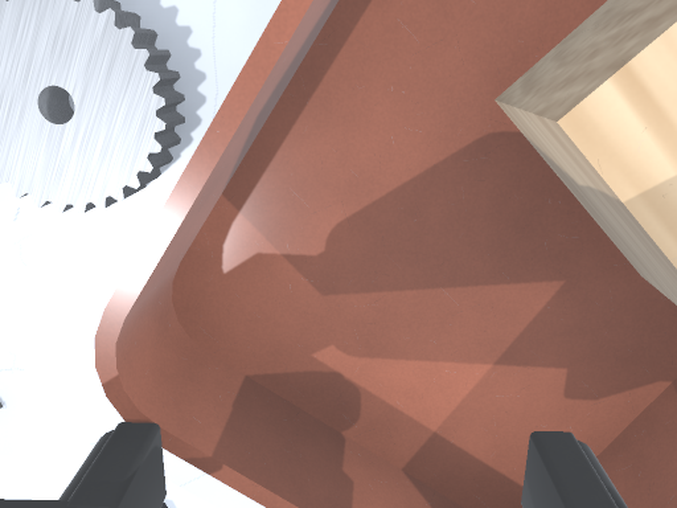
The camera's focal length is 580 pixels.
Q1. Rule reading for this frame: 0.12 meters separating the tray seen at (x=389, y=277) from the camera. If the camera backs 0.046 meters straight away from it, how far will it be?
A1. 0.166 meters.

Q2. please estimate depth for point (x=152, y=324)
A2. 0.114 meters.

